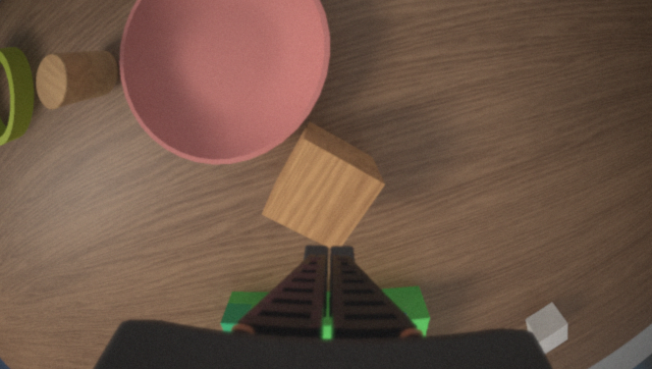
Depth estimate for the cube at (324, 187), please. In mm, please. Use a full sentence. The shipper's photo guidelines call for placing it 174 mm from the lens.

Seen from the camera, the cube at (324, 187) lies at a depth of 151 mm.

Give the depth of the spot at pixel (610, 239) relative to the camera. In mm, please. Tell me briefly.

The depth of the spot at pixel (610, 239) is 221 mm.

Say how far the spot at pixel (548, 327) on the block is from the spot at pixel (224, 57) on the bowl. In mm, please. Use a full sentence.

A string stretched from the spot at pixel (548, 327) on the block to the spot at pixel (224, 57) on the bowl would measure 376 mm.

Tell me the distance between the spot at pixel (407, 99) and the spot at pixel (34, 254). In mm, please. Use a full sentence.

Going straight from the spot at pixel (407, 99) to the spot at pixel (34, 254) covers 429 mm.

